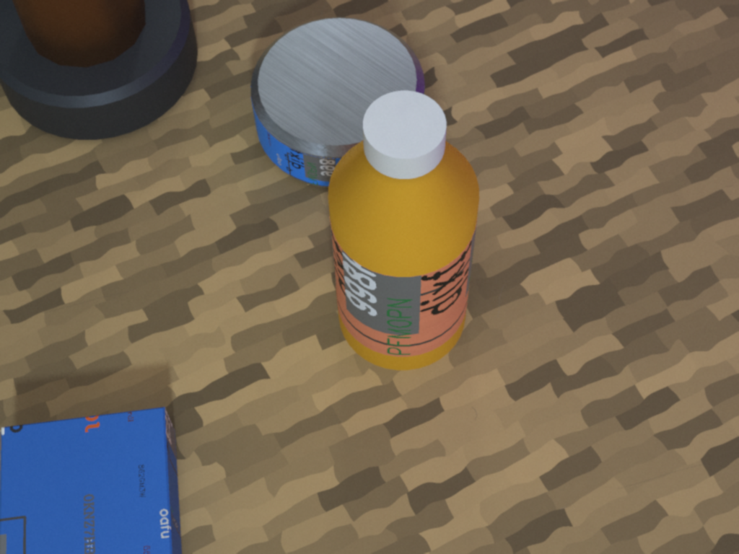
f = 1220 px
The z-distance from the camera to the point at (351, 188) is 460 mm.
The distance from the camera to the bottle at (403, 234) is 456 mm.
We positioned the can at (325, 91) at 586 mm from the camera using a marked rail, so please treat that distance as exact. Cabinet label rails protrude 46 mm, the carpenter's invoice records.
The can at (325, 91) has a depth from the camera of 586 mm.
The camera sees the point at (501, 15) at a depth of 652 mm.
